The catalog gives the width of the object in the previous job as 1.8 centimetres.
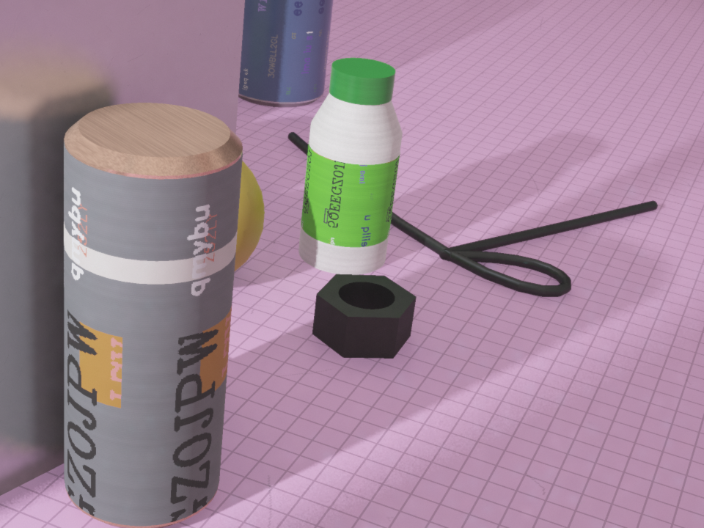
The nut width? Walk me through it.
Distance ~ 51.6 cm
Edge pixels: (313, 314), (413, 317)
Size in pixels = sqrt((413 - 313)**2 + (317 - 314)**2) = 100 px
Focal length ~ 1190 px
Actual size = distance * size in pixels / focal length = 51.6 * 100 / 1190 = 4.3 cm
